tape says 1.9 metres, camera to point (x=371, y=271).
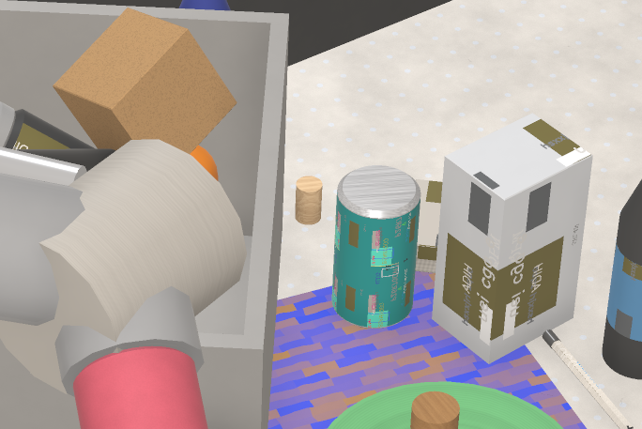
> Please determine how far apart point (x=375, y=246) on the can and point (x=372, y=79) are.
0.31 metres
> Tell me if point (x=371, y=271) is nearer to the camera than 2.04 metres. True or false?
True
